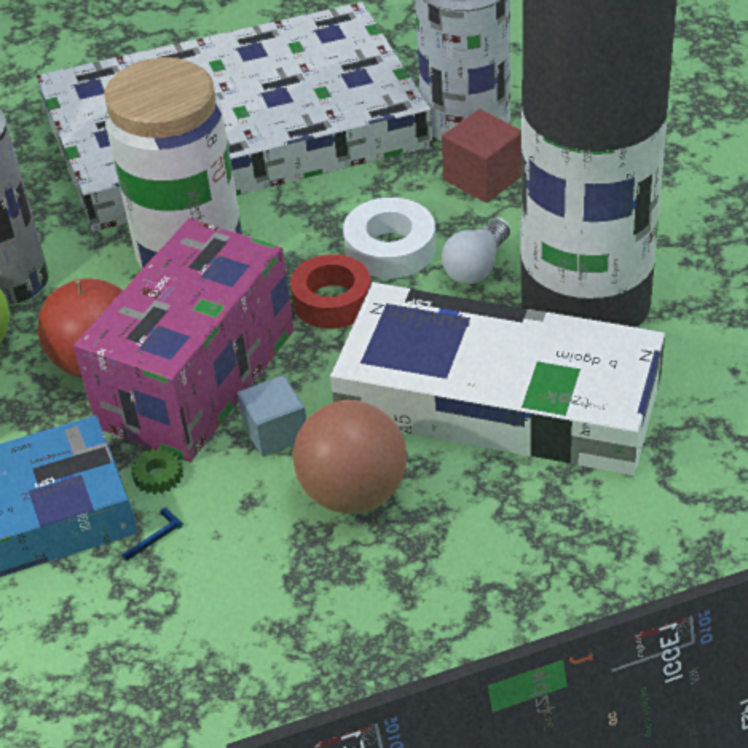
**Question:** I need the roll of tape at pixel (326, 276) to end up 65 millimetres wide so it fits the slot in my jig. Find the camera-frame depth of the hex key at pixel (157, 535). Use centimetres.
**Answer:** 97

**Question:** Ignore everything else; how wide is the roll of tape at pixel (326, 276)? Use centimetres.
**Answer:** 4.9

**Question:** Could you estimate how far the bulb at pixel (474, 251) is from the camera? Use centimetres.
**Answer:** 109.6

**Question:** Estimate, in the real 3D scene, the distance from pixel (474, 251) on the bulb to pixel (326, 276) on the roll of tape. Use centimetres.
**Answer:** 10.3

